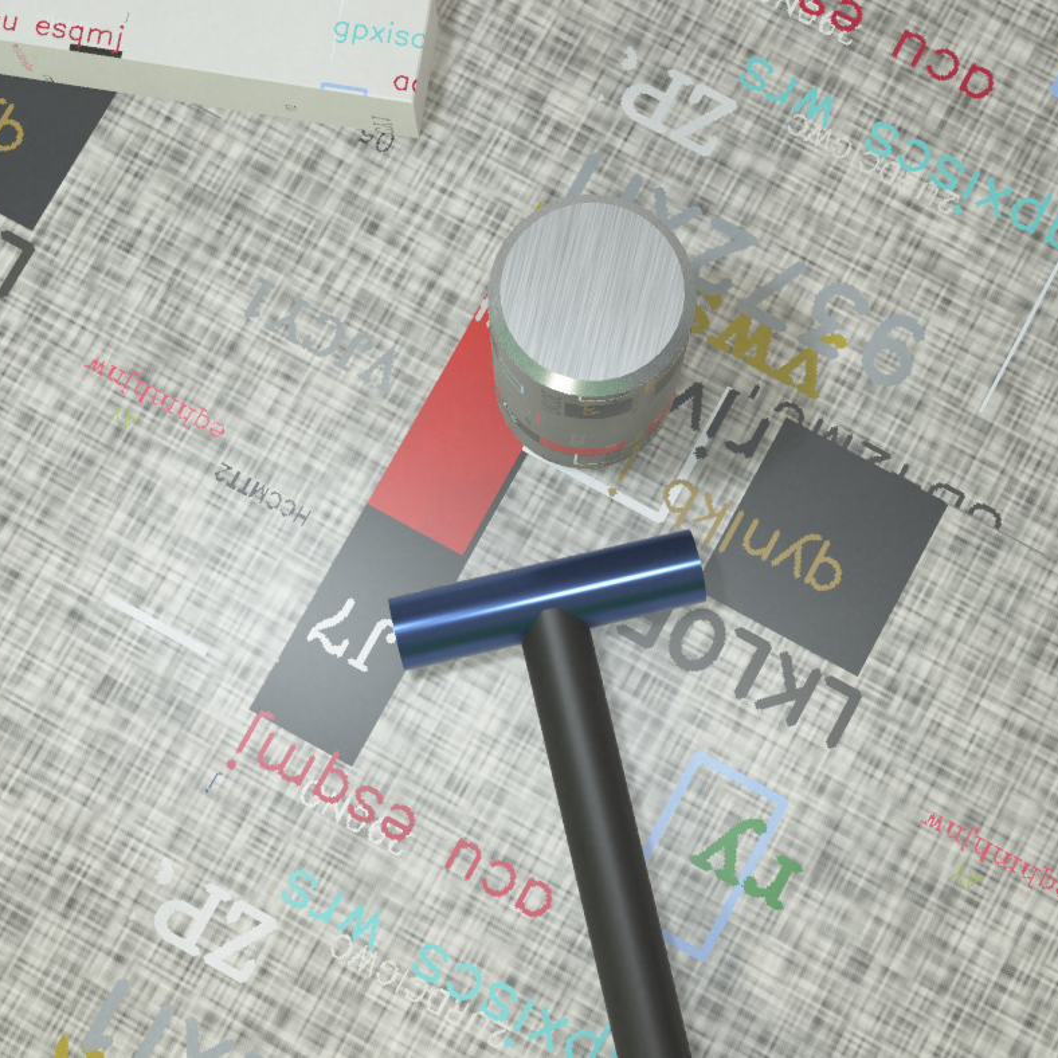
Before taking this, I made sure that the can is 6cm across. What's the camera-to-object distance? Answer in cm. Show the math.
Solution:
Real span ≈ 6.0 cm (your figure)
Opposite edges: (490, 331), (690, 331)
Span in pixels = 690 − 490 = 200 px
Focal length ≈ 2210 px
Depth = focal length × real span / span in pixels = 2210 × 6.0 / 200 = 66.3 cm
